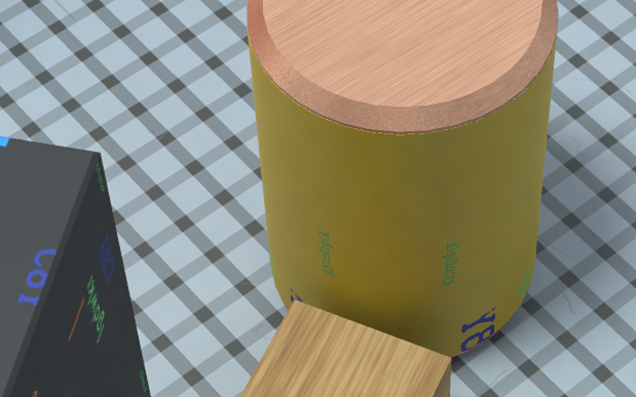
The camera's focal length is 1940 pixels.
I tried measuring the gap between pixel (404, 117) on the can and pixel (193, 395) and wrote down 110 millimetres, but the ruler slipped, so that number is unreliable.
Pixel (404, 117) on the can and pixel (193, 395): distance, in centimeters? 12.2 cm
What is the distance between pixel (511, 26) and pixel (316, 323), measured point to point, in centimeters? 9.8 cm
